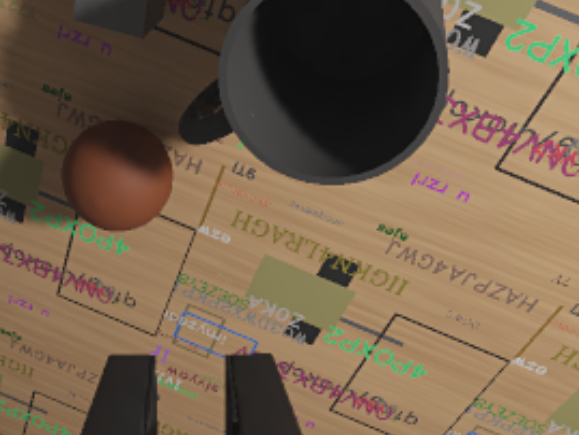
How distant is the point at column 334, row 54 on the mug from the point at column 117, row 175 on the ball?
115 millimetres.

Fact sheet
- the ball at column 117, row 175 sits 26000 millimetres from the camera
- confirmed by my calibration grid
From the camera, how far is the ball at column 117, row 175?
It looks closer to 320 millimetres, so I'd double-check that 26000 millimetres.

